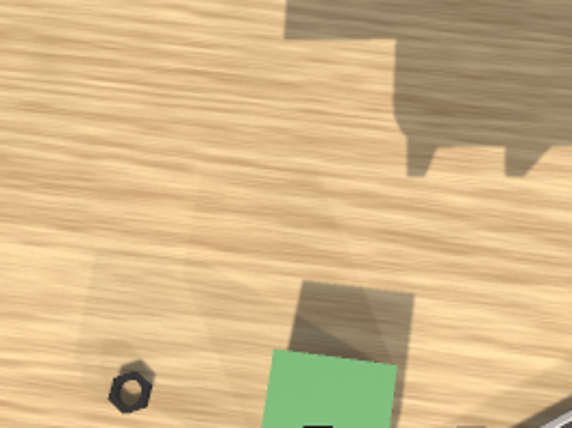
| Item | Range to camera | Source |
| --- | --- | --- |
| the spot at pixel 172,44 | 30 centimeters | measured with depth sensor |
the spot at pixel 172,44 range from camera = 30 centimeters
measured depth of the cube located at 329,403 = 25 centimeters
